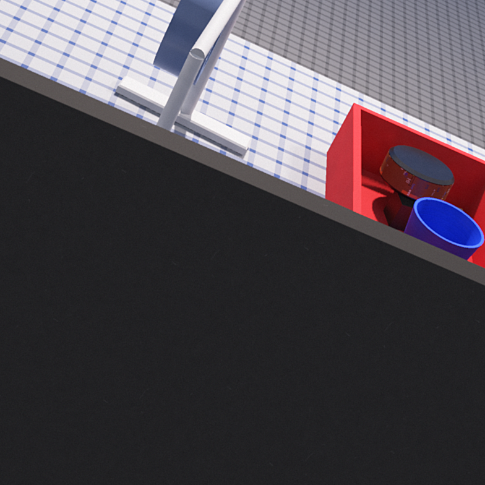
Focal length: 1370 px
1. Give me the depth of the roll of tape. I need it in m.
Approx. 1.38 m
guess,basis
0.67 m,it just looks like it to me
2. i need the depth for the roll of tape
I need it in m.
Approx. 1.38 m
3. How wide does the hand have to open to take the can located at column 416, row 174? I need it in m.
Approx. 0.08 m
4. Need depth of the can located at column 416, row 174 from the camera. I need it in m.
Approx. 1.57 m
